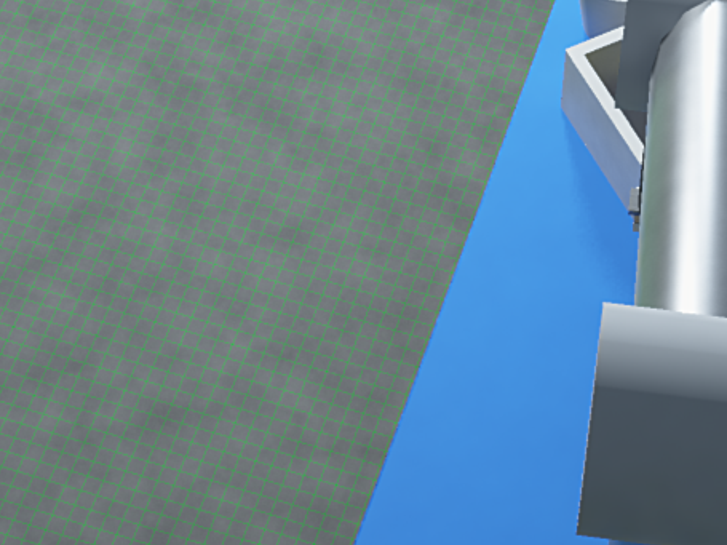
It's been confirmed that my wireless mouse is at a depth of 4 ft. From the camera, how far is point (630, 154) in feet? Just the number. 6.7
